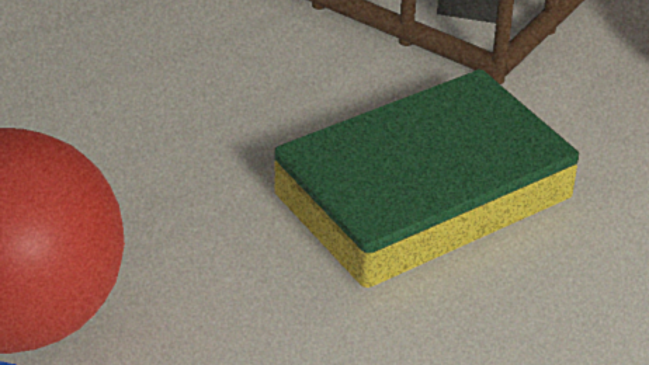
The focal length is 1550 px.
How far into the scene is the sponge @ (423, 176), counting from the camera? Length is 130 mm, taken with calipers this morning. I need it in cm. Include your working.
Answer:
Actual size = 13.0 cm (your figure)
Opposite edges: (305, 225), (541, 119)
Size in the image = √((541 - 305)² + (225 - 119)²) = 259 px
Distance from the camera = focal length · actual size / size in the image = 1550 · 13.0 / 259 = 77.8 cm
